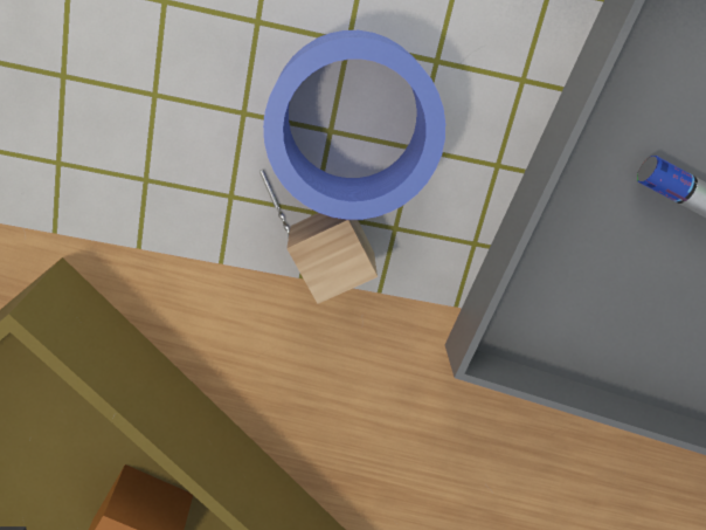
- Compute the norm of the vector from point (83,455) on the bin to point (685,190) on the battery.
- 43.7 cm.
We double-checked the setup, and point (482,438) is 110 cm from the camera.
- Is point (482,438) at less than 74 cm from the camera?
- No.
